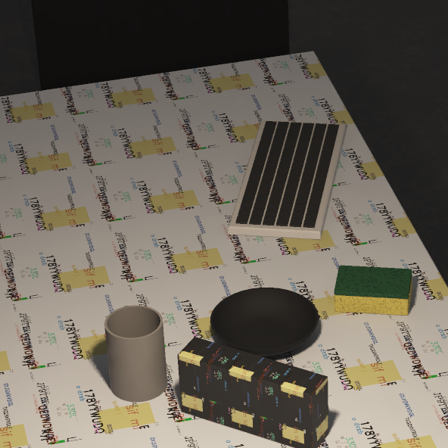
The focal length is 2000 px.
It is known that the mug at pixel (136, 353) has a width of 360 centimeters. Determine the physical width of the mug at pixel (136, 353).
That 360 centimeters doesn't fit this picture. I'd estimate 7 centimeters.
